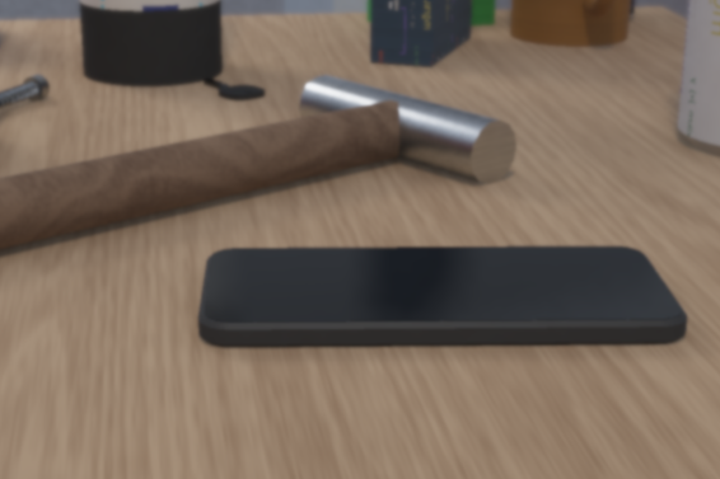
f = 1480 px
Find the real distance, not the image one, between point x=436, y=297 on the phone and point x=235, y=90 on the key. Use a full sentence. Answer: A string stretched from point x=436, y=297 on the phone to point x=235, y=90 on the key would measure 12.6 in.
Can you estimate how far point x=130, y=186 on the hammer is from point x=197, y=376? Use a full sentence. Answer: The Euclidean distance from point x=130, y=186 on the hammer to point x=197, y=376 measures 5.5 in.
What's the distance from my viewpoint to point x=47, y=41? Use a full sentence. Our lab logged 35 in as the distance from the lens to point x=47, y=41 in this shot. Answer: Measured from the camera, point x=47, y=41 is 35 in away.
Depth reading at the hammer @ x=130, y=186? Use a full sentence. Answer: Relative to the camera, the hammer @ x=130, y=186 sits at a depth of 21.4 in.
